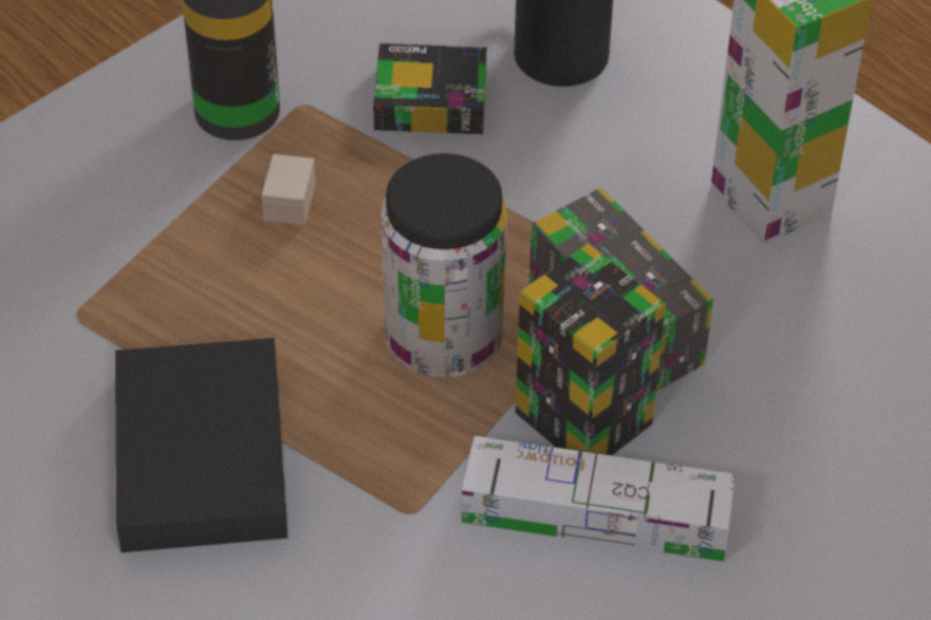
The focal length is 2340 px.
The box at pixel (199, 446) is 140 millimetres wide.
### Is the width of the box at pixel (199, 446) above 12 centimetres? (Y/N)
Y

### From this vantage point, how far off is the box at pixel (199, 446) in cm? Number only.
200

